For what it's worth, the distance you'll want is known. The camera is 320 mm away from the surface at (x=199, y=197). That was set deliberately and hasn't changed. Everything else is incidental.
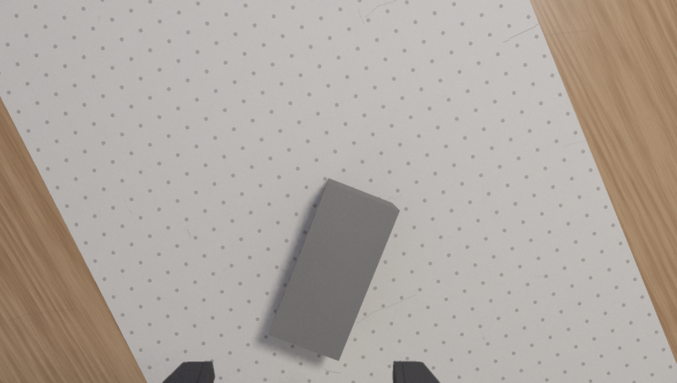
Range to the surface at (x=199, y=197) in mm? 320 mm.
